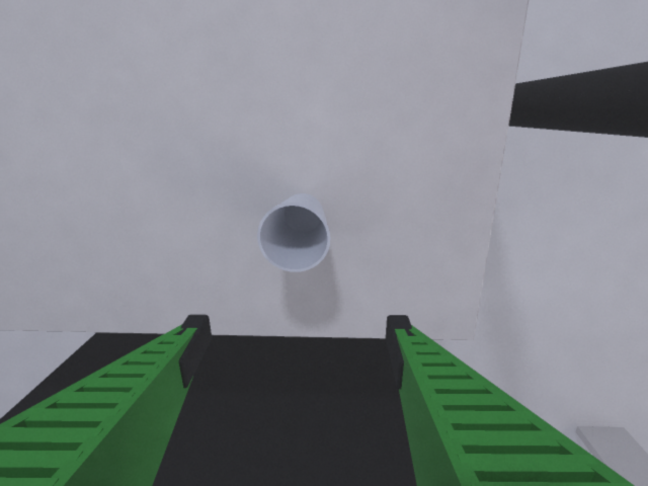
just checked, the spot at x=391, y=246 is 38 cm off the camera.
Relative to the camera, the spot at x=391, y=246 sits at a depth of 38 cm.
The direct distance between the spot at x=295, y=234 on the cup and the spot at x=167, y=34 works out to 21 cm.
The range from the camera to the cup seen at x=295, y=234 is 37 cm.
